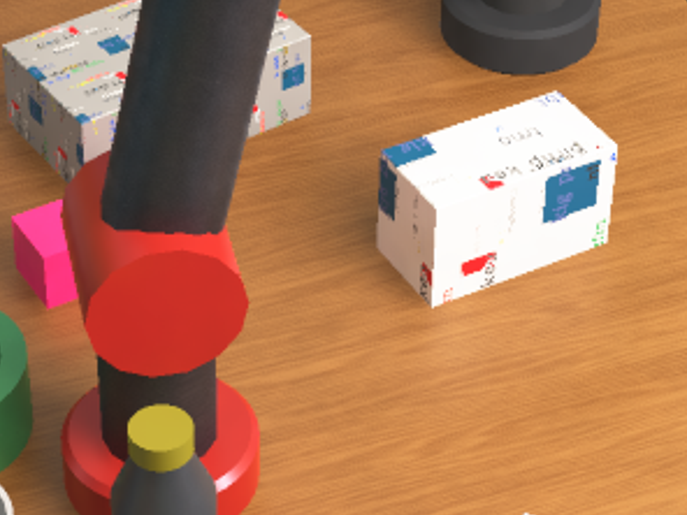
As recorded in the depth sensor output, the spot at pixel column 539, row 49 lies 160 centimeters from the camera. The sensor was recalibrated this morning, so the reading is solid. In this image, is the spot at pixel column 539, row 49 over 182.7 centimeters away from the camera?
No
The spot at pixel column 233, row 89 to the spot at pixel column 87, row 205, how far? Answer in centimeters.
About 12.9 centimeters
